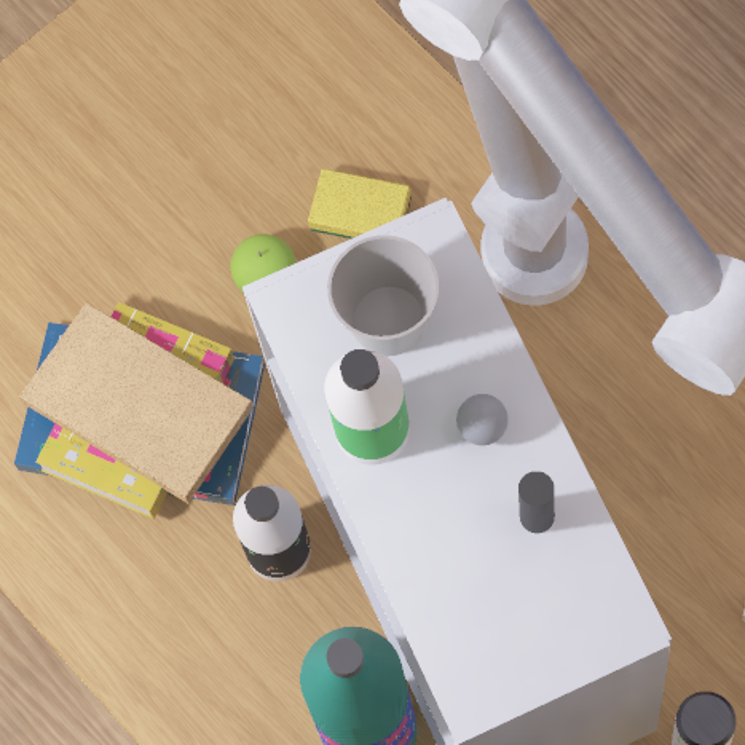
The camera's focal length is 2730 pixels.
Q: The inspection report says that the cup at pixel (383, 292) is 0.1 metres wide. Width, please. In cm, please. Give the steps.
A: Actual size = 10.0 cm (given)
There's nothing to calculate: the width is 10.0 cm.
